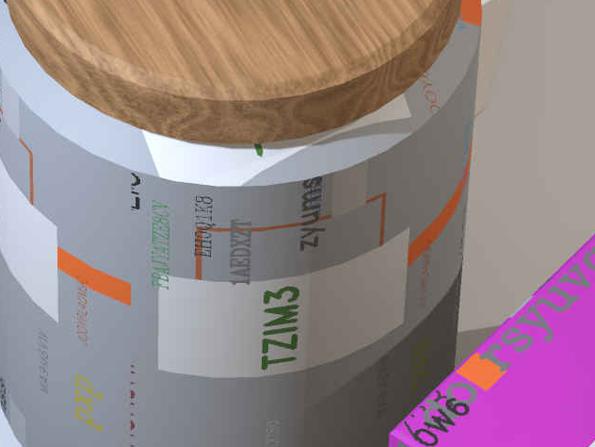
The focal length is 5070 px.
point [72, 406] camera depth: 943 millimetres
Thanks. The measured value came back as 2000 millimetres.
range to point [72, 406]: 2000 millimetres
